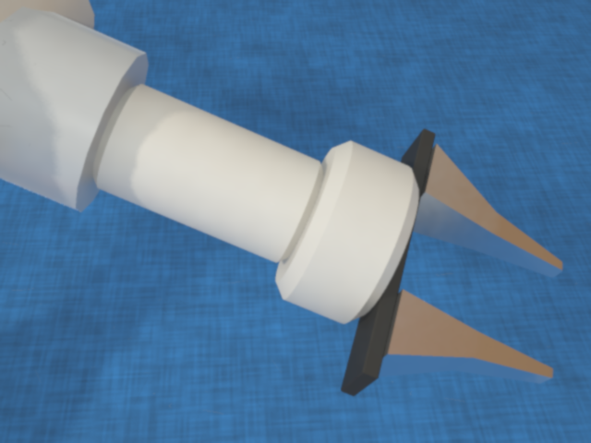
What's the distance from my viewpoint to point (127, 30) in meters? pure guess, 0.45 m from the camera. About 1.034 m.
